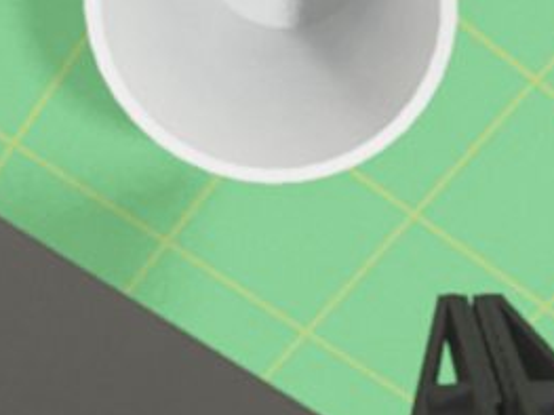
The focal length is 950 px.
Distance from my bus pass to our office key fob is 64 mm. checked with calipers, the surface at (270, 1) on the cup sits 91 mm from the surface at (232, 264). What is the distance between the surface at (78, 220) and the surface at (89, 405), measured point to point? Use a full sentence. As the crow flies, the surface at (78, 220) to the surface at (89, 405) is 1083 mm.
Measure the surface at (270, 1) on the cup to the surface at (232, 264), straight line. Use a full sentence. Measured point to point, the surface at (270, 1) on the cup and the surface at (232, 264) are 91 mm apart.
